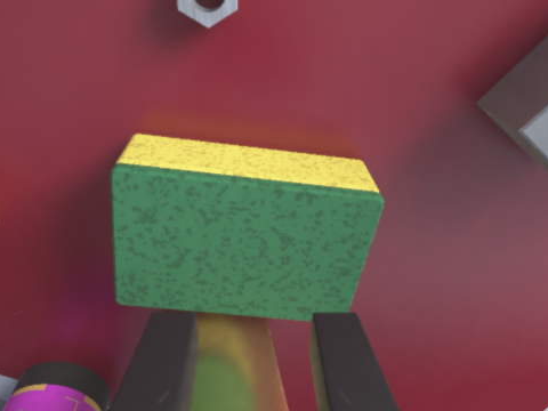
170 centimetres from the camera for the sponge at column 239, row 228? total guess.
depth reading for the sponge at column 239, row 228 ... 15.6 centimetres
